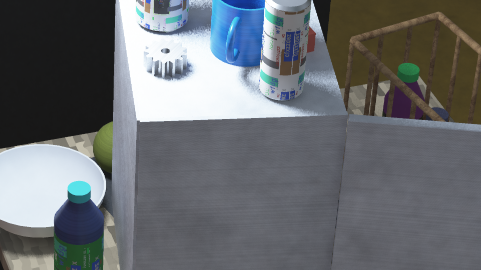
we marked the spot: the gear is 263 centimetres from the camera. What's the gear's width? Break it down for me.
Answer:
Distance ~ 263.0 cm (from the question)
Edge pixels: (144, 57), (187, 59)
Apparent size = sqrt((187 - 144)**2 + (59 - 57)**2) = 43 px
Focal length ~ 1800 px
True size = distance * apparent size / focal length = 263.0 * 43 / 1800 = 6.3 cm
